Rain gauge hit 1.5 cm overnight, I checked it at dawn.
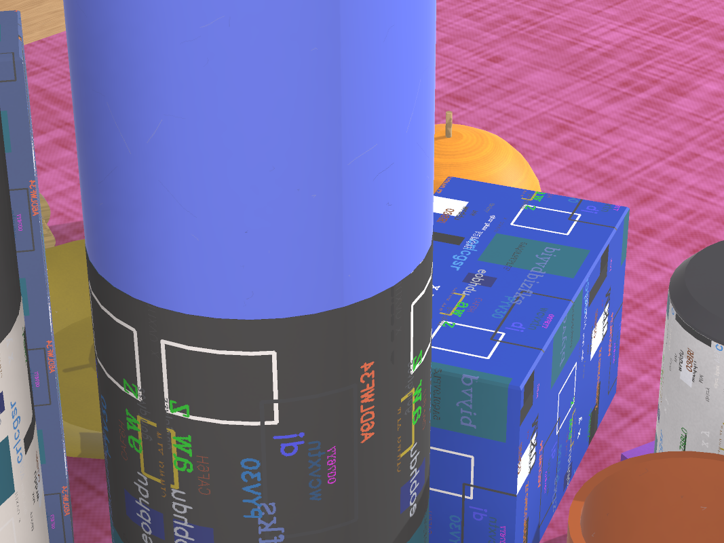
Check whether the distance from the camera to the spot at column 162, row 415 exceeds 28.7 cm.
Yes

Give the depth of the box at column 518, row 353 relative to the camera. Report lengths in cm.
55.9 cm

